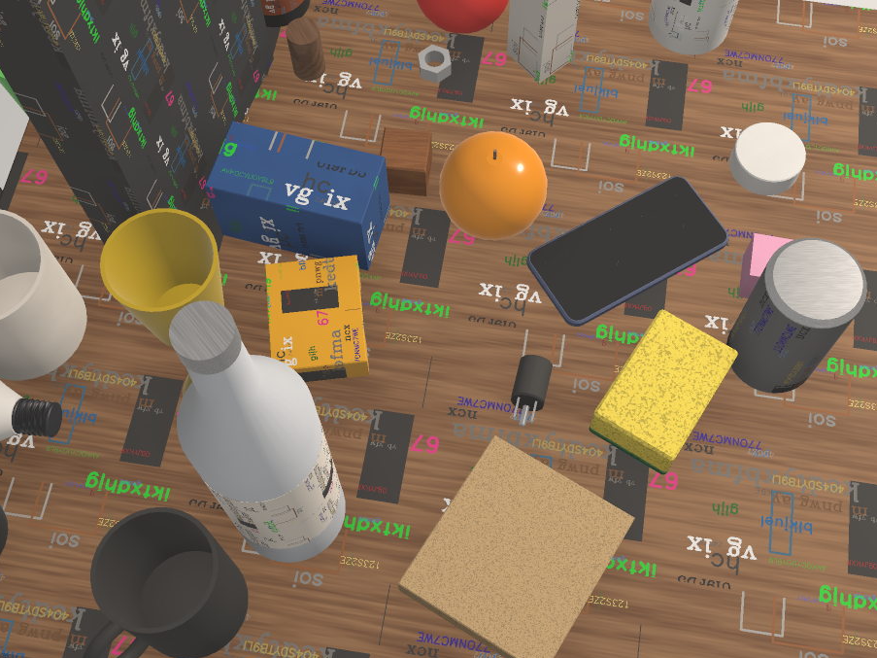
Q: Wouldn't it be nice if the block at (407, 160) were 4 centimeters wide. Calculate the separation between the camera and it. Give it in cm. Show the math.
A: True size ≈ 3.4 cm
Edge pixels: (386, 159), (430, 164)
Size in pixels = sqrt((430 - 386)^2 + (164 - 159)^2) = 44 px
Focal length ≈ 1110 px
Distance = focal length * true size / size in pixels = 1110 * 3.4 / 44 = 85.8 cm
